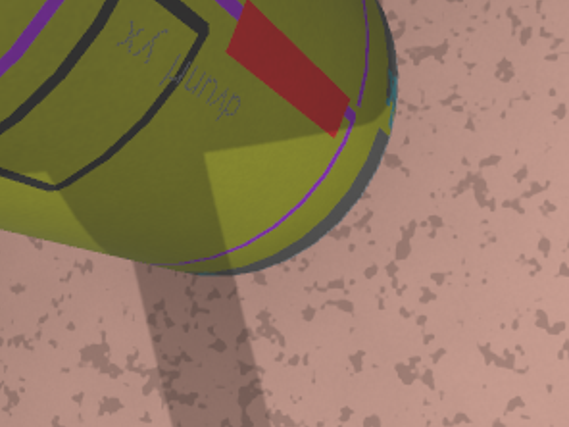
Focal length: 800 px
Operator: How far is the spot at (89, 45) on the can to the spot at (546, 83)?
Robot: 9.4 cm.
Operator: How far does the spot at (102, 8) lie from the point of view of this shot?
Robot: 8.6 cm.
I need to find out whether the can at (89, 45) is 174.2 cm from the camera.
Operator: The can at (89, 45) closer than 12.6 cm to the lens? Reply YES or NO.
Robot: YES.
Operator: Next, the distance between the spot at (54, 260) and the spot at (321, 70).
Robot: 9.1 cm.
